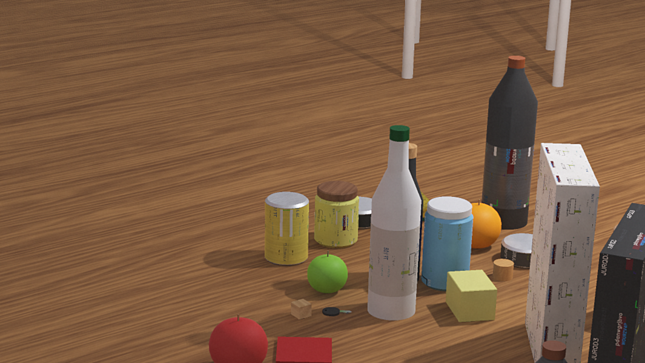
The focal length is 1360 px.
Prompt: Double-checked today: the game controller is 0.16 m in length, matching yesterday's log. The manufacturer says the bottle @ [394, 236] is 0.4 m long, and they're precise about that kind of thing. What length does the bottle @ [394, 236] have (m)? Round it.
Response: 0.4 m

